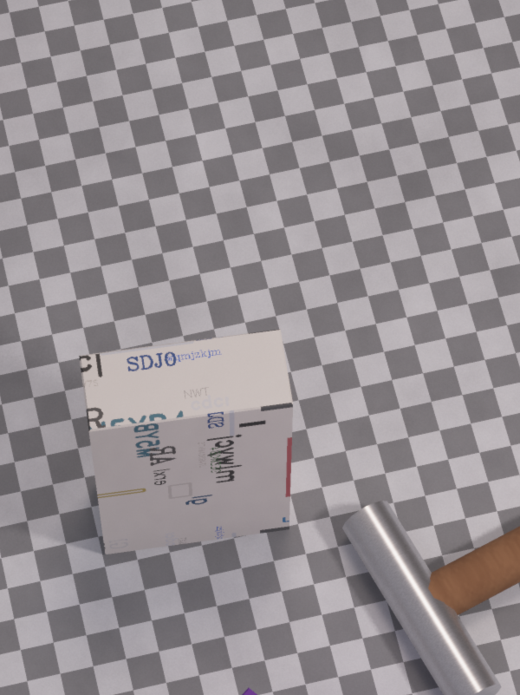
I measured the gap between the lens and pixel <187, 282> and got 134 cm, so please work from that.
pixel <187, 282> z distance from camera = 134 cm
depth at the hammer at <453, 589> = 125 cm
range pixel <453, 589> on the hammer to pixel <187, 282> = 21 cm
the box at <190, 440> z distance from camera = 117 cm
